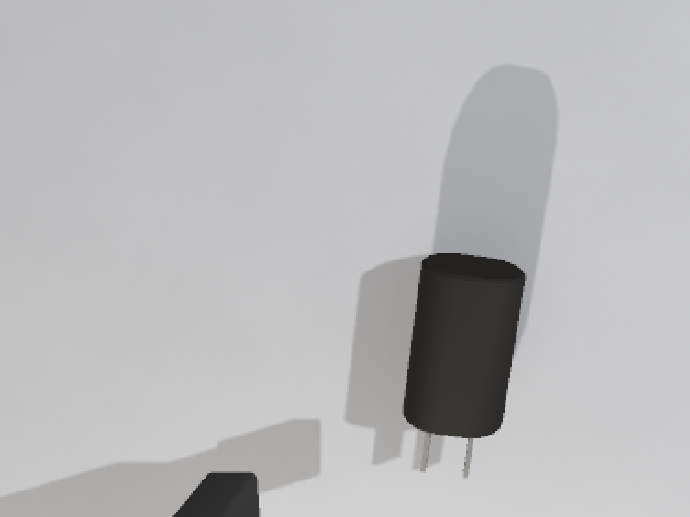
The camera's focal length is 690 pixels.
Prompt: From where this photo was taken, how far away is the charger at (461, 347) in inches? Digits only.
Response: 7.4

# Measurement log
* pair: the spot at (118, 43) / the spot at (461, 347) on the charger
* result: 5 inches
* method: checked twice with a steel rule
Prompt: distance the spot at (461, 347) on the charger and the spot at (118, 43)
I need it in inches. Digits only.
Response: 5

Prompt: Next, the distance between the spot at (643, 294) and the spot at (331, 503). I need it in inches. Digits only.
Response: 4.7

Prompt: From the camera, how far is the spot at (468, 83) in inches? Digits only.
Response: 7.3

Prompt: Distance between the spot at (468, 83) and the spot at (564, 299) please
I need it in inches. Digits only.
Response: 2.7

